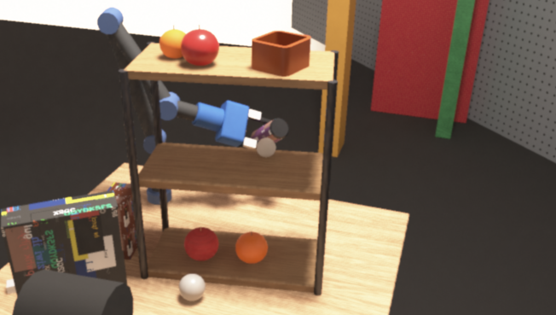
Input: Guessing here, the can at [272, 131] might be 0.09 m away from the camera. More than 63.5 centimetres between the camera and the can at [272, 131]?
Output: Yes.
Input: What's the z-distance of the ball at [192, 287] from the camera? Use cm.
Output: About 122.3 centimetres.
